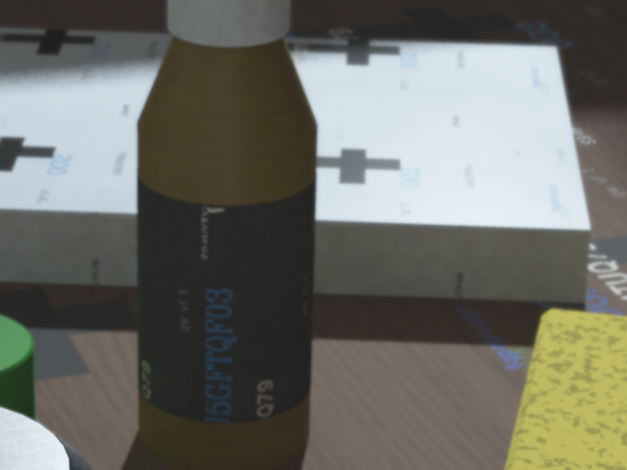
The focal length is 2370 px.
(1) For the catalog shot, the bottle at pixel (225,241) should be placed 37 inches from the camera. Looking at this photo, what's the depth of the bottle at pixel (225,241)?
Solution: Approximately 22.9 inches
